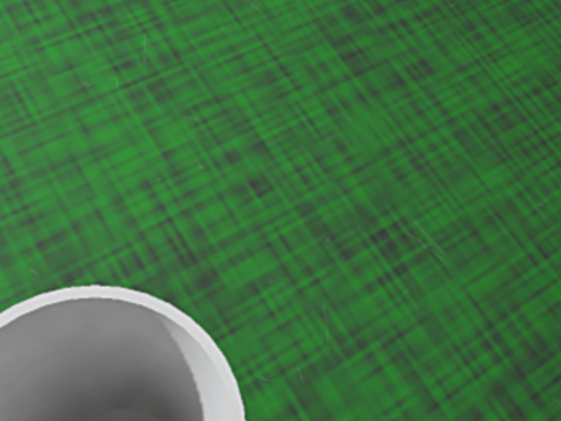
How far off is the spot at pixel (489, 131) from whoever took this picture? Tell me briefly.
Depth: 355 mm.
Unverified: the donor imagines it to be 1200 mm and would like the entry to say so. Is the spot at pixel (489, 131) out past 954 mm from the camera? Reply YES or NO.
NO
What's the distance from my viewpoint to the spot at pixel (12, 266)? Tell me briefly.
Depth: 290 mm.
